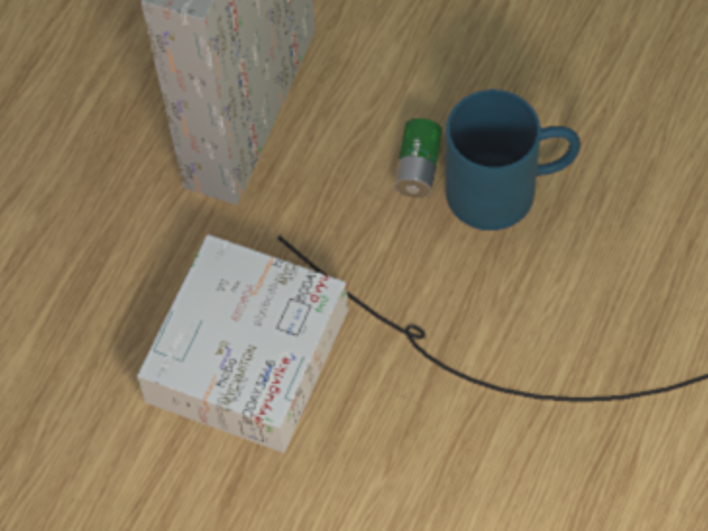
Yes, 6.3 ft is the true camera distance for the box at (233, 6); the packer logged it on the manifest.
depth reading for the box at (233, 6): 6.3 ft.
